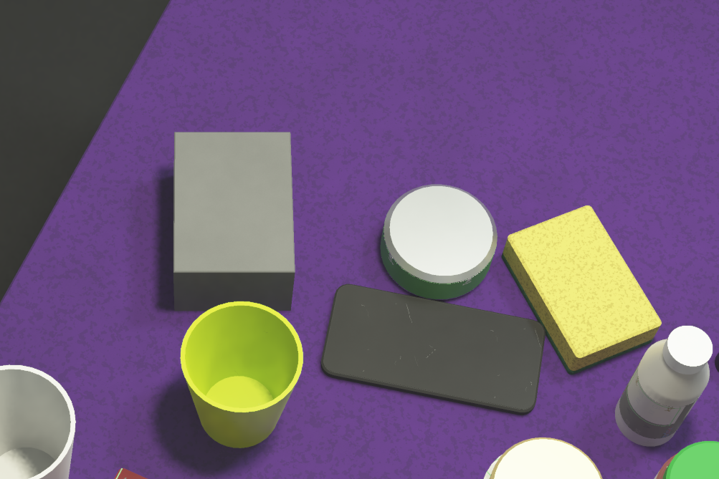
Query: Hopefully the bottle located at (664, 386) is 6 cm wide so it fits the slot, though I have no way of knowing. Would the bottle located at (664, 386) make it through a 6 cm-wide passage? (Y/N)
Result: Y
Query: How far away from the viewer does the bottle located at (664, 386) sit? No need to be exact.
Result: 111 cm
